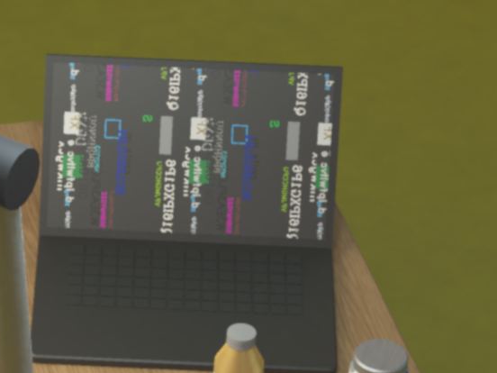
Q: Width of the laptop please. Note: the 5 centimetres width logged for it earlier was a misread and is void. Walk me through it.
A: Distance from the camera ≈ 331.1 cm
Edges: (39, 208), (333, 221)
Apparent span = √((333 − 39)² + (221 − 208)²) = 294 px
Focal length ≈ 2900 px
Physical span = distance from the camera × apparent span ÷ focal length = 331.1 × 294 ÷ 2900 = 33.6 cm
